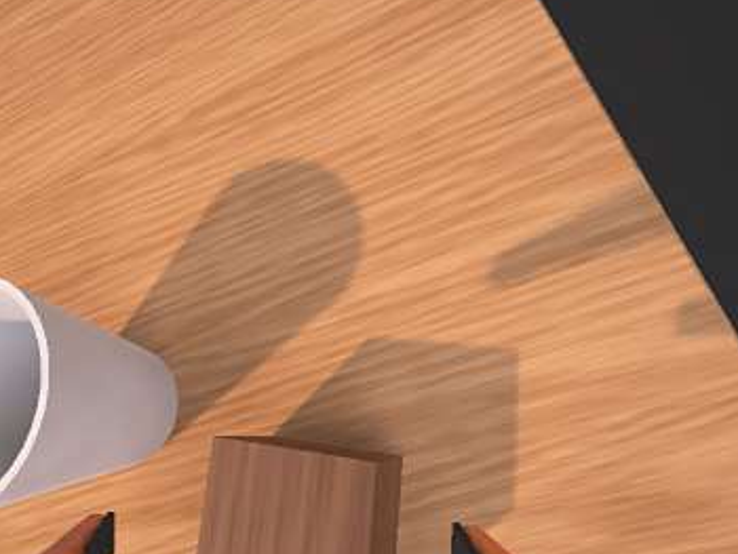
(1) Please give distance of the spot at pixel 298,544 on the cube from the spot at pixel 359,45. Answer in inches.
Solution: approx 9.2 inches
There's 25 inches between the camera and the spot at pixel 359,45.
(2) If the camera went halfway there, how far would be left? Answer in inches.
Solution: That comes to 12.5 inches.
